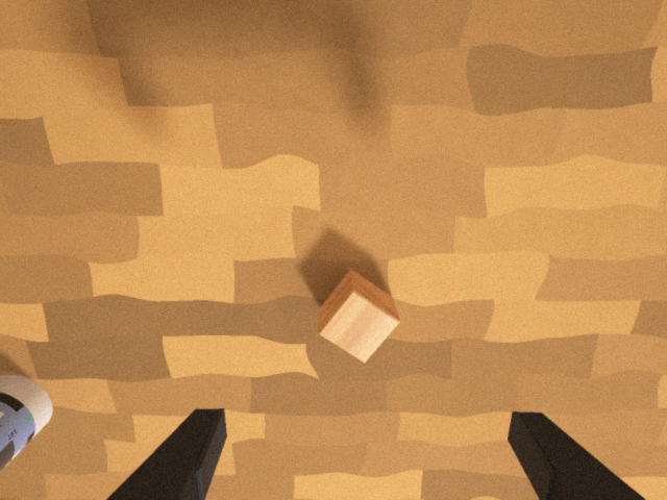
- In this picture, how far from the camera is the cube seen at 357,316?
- ~19.2cm
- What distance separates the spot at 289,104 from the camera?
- ~19cm
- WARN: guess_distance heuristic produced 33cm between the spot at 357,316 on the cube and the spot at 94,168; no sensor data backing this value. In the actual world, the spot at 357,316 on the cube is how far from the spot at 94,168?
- ~15.4cm
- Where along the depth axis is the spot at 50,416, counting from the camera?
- ~24.8cm
